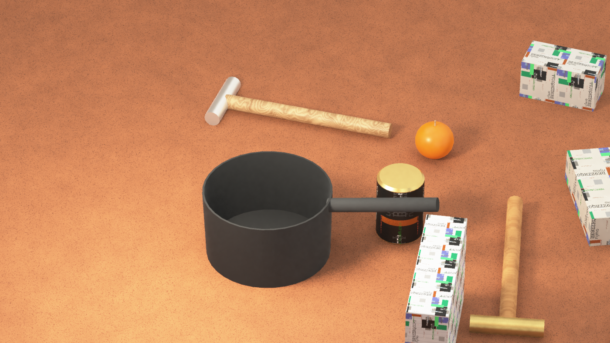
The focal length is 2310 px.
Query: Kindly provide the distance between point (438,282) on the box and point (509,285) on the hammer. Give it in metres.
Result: 0.24 m
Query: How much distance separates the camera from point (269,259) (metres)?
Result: 3.49 m
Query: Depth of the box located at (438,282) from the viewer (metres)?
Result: 3.28 m
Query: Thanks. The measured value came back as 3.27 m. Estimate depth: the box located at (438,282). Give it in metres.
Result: 3.27 m
